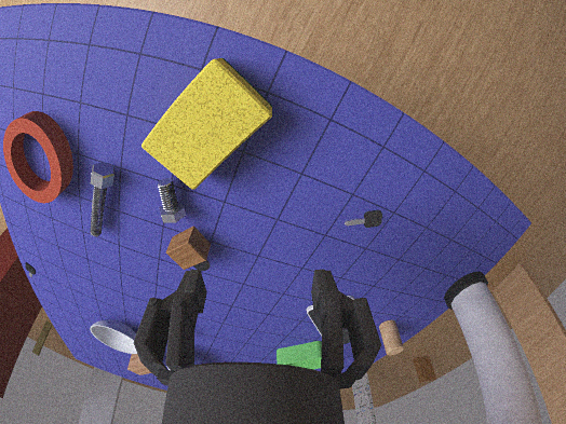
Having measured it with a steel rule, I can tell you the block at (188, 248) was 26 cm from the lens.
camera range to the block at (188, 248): 26 cm
